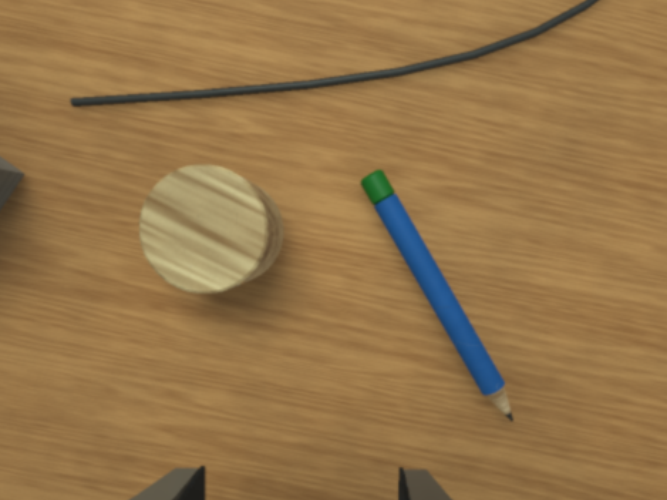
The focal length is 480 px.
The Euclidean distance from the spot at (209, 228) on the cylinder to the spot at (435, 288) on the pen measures 84mm.
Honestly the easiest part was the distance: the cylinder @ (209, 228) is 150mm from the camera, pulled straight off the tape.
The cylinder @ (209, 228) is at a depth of 150mm.
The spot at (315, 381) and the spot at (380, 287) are 44mm apart.
